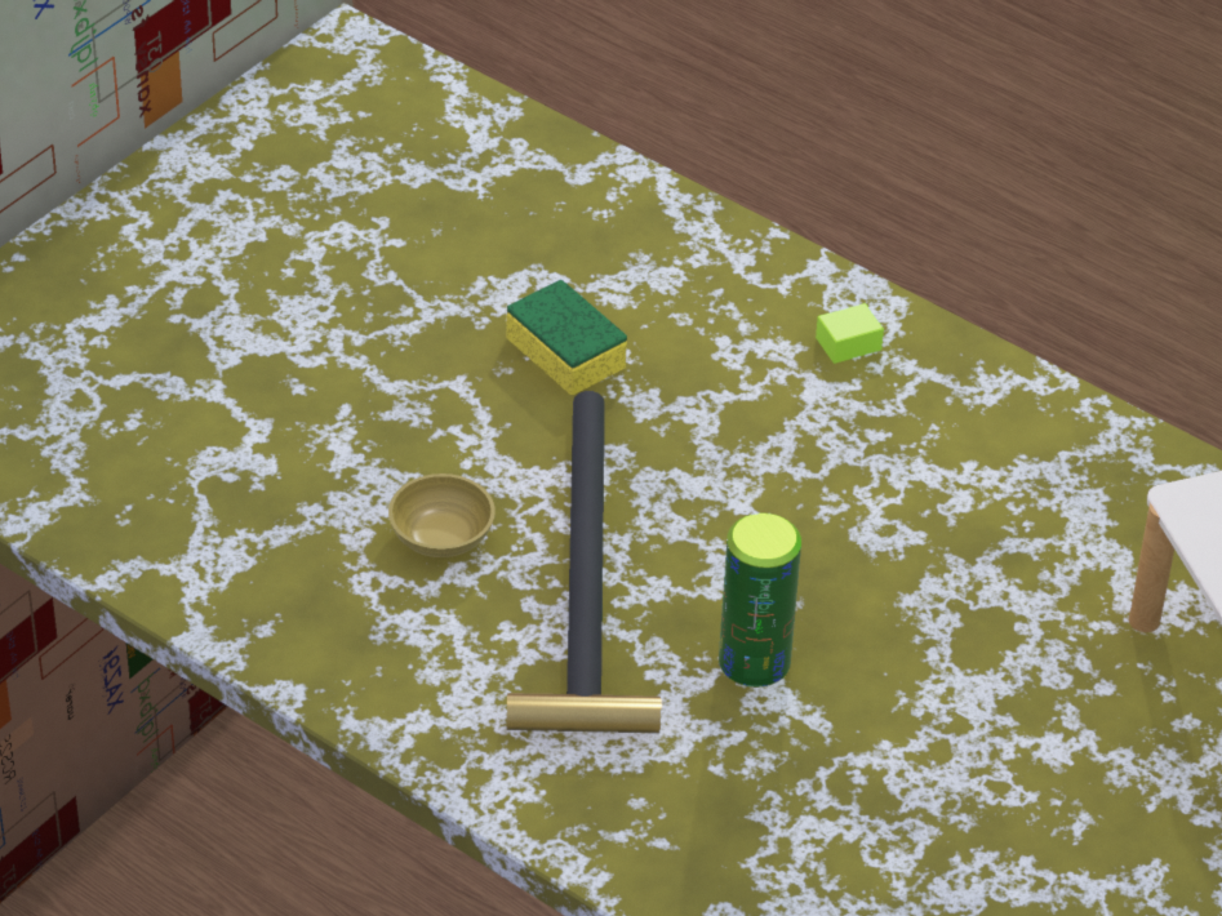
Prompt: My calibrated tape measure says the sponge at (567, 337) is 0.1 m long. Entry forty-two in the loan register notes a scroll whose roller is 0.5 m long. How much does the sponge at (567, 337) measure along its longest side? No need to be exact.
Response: 0.1 m

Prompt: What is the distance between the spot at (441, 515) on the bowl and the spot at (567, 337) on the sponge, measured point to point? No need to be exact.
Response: 0.2 m

